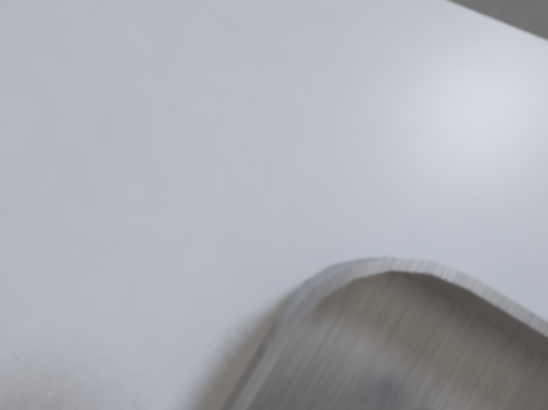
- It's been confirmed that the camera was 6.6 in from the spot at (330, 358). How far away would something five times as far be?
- 33 in.
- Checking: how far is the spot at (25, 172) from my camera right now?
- Approx. 7.2 in.
